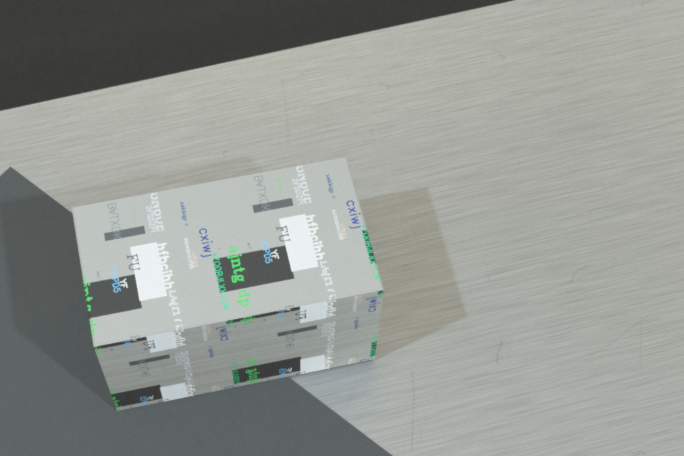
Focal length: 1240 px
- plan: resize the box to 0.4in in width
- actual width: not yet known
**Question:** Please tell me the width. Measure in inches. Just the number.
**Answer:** 4.8

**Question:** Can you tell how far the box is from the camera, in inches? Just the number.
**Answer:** 20.7

